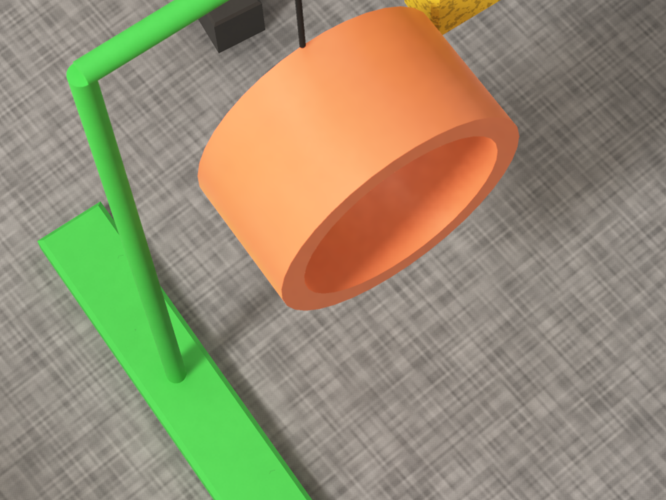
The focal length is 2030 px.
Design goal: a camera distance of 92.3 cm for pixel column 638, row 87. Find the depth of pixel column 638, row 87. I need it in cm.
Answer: About 84.3 cm
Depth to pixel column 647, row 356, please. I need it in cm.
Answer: About 79.8 cm
